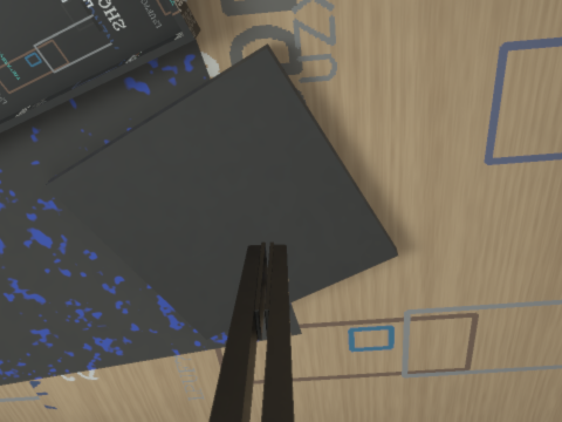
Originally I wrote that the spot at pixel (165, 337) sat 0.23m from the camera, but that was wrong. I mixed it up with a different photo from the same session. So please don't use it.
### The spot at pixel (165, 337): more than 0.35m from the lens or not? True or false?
false

